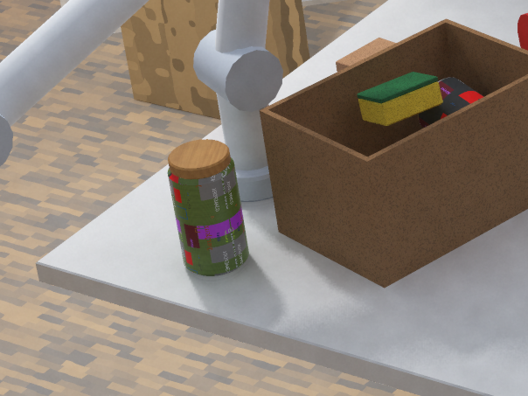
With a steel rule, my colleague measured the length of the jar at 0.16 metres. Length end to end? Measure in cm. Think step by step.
Real span ≈ 16.0 cm, as given
There's nothing to calculate: the length is 16.0 cm.
